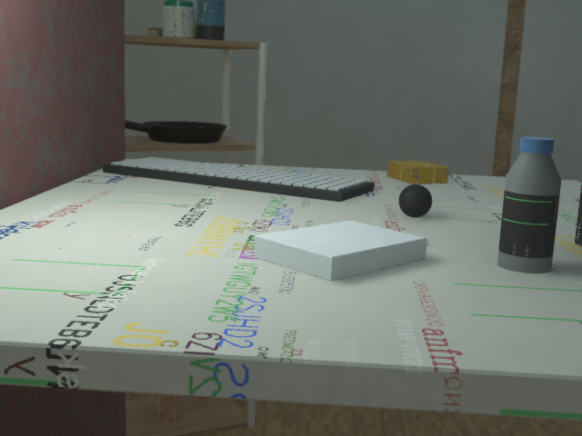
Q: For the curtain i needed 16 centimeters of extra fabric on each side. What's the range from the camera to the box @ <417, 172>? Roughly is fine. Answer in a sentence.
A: The box @ <417, 172> has a depth from the camera of 125 centimeters.
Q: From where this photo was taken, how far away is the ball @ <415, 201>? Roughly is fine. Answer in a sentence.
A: The distance from the camera to the ball @ <415, 201> is 93 centimeters.
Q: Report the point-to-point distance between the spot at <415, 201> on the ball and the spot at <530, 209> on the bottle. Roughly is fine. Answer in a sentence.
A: The straight-line distance between the spot at <415, 201> on the ball and the spot at <530, 209> on the bottle is 25 centimeters.
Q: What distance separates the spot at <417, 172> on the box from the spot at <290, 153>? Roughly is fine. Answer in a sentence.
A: The straight-line distance between the spot at <417, 172> on the box and the spot at <290, 153> is 346 centimeters.
